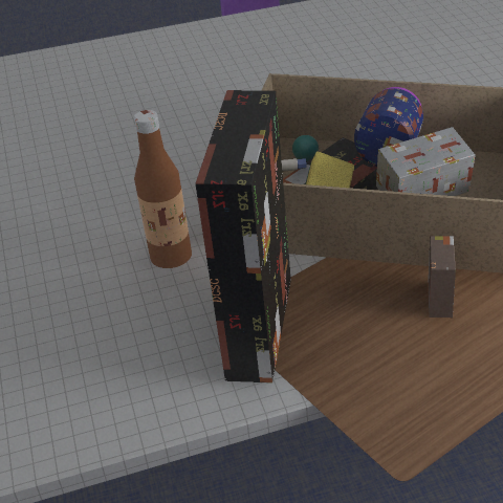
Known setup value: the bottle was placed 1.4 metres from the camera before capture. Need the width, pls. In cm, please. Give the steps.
Distance from the camera ≈ 140.0 cm (given)
Opposite edges: (137, 192), (181, 185)
Apparent size = √((181 − 137)² + (192 − 185)²) = 45 px
Focal length ≈ 950 px
Physical size = distance from the camera × apparent size ÷ focal length = 140.0 × 45 ÷ 950 = 6.6 cm
